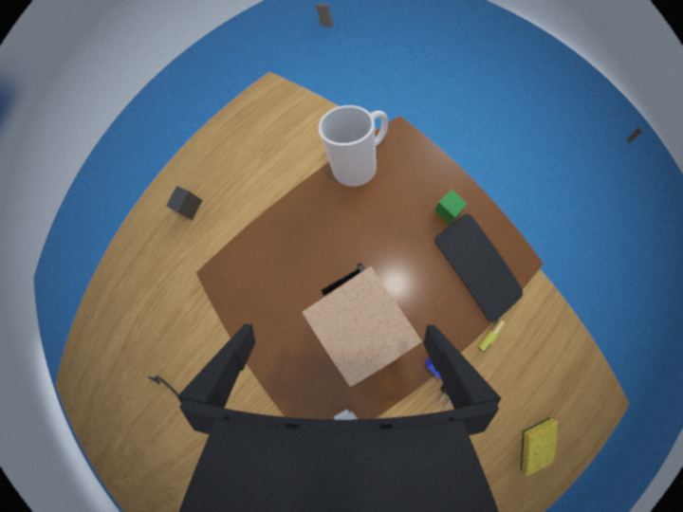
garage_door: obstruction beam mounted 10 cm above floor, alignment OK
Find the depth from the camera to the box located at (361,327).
24.8 cm
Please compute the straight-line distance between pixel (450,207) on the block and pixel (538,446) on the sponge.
40.6 cm
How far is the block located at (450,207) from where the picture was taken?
31.4 cm
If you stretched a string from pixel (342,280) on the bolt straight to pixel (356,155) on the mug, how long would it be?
16.5 cm
